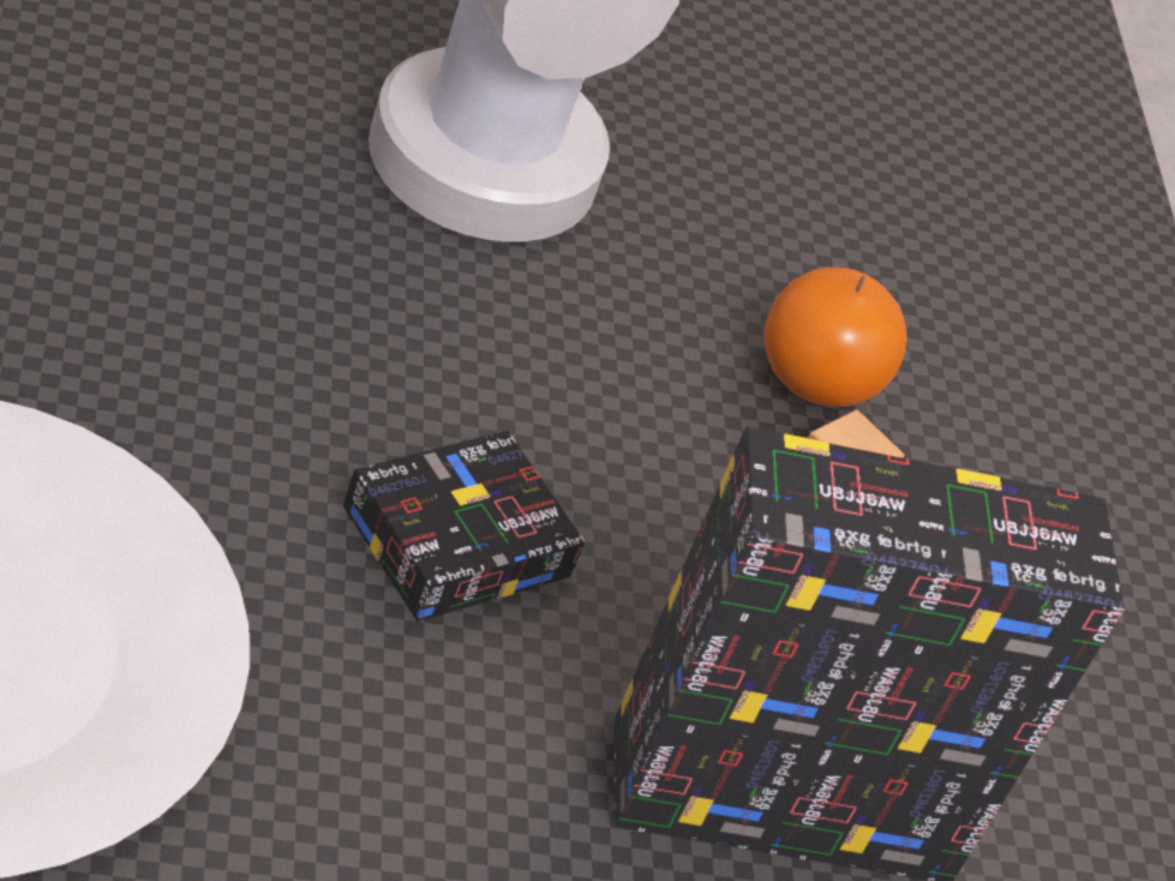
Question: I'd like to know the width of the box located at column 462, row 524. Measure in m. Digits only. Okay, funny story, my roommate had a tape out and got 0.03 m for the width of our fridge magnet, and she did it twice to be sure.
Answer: 0.09

